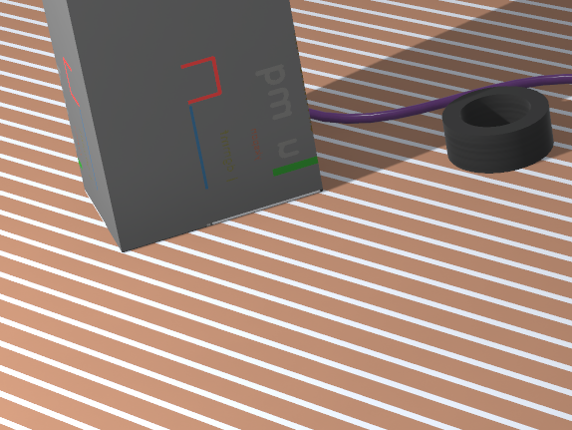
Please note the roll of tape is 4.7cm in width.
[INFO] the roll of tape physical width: 4.7cm.
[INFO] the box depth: 101.9cm.
